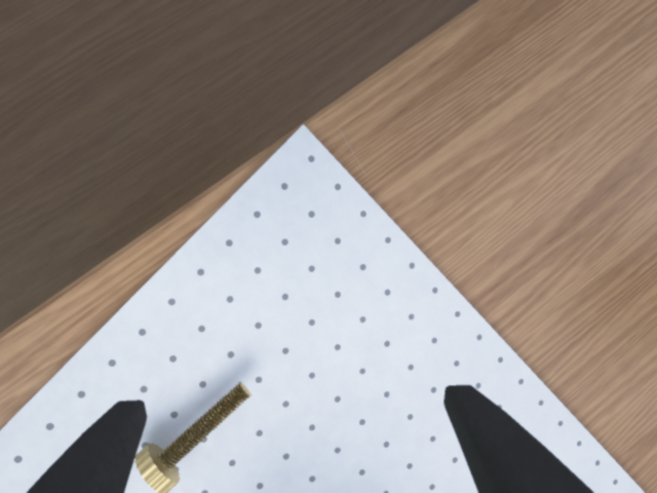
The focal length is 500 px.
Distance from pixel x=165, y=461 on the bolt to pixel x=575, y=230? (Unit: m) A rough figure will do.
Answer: Around 0.22 m.
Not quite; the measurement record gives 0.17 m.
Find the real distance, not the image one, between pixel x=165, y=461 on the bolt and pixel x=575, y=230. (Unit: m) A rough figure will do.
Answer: 0.17 m.
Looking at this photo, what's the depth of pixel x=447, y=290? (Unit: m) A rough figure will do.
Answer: Around 0.18 m.
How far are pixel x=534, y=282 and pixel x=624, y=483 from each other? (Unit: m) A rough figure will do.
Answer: Around 0.1 m.
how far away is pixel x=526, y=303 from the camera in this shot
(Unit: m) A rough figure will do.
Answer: Around 0.2 m.
